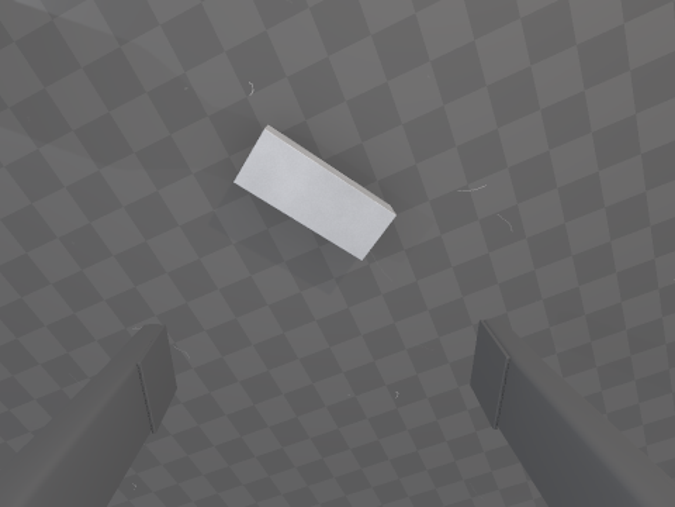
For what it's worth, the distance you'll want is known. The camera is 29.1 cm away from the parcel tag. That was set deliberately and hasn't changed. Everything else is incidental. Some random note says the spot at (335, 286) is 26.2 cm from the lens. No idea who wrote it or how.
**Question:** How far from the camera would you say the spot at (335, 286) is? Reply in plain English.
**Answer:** Estimated at 25.8 cm.

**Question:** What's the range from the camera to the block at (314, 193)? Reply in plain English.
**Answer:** The camera is 21.3 cm from the block at (314, 193).

